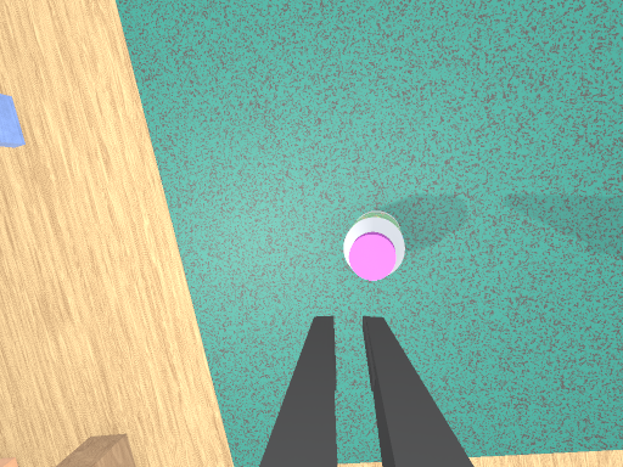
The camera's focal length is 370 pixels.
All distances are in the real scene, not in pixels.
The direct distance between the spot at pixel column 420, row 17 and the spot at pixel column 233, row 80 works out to 17.3 centimeters.
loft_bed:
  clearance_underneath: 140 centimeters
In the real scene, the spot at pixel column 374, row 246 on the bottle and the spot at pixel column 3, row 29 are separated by 186.4 centimeters, point to point.
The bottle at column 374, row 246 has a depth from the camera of 23.5 centimeters.
